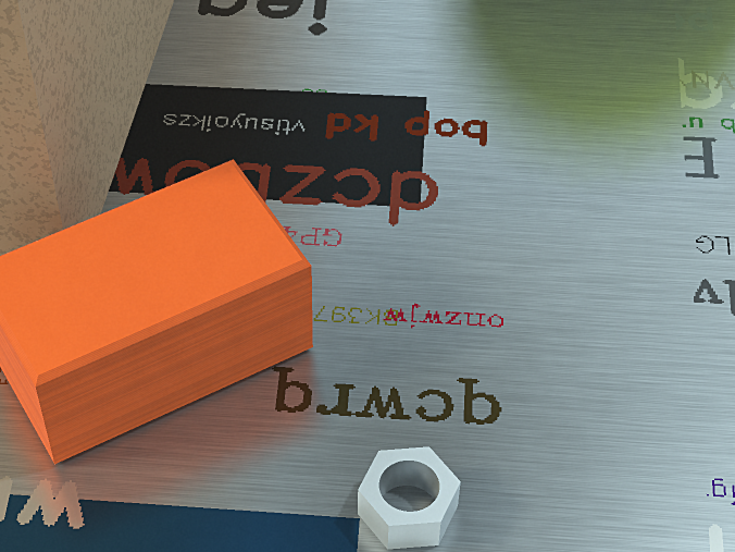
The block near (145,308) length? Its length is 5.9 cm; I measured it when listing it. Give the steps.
True size = 5.9 cm, as given
Answer: 5.9 cm
